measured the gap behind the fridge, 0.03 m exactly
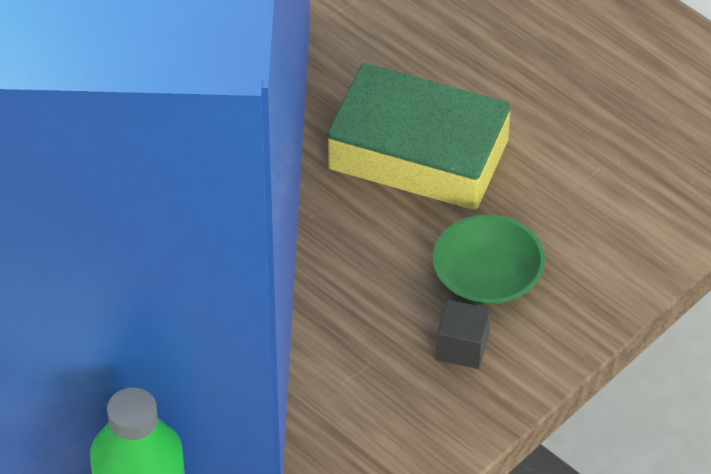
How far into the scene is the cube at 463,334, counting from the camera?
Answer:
2.02 m
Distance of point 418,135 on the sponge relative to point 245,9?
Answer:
0.44 m
